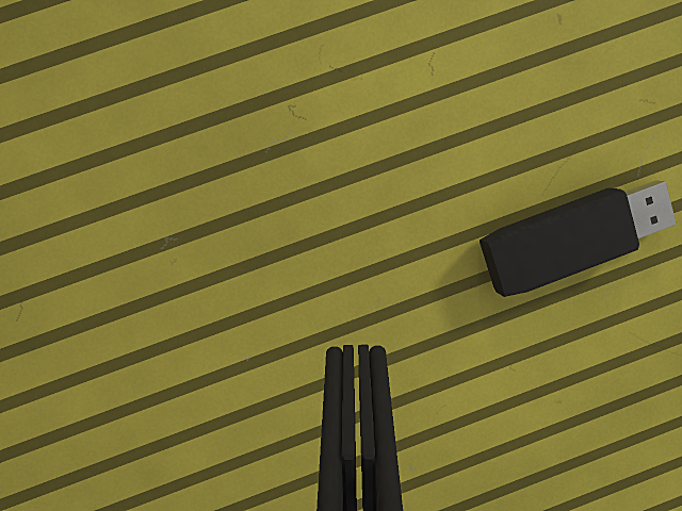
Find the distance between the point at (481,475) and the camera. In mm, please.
Approximately 174 mm
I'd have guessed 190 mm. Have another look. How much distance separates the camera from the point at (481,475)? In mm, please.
Approximately 174 mm
